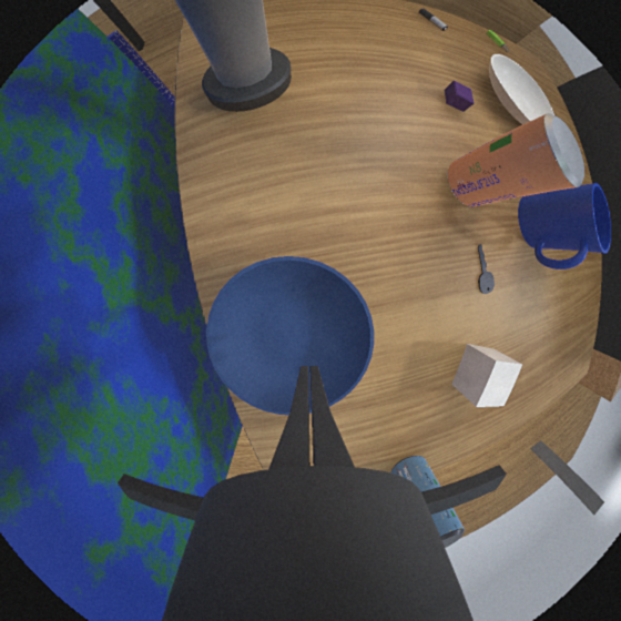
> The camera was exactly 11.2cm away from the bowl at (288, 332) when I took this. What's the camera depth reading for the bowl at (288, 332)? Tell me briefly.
The depth is 11.2cm.
